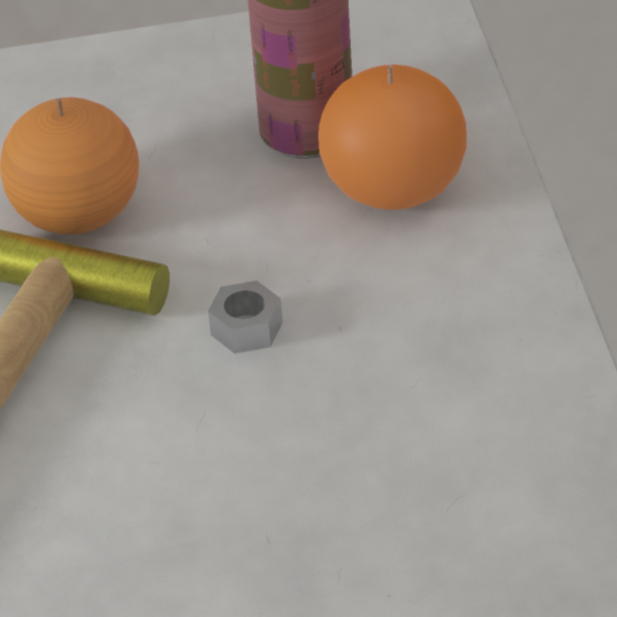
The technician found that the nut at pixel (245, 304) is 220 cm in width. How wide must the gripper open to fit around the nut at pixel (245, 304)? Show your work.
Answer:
220 cm can't be right, so I'll go by the picture.
Depth: about 107.3 cm
Edge pixels: (209, 323), (281, 310)
Size in pixels = sqrt((281 - 209)^2 + (323 - 310)^2) = 73 px
Focal length: about 2160 px
Actual size = depth * size in pixels / focal length = 107.3 * 73 / 2160 = 3.6 cm
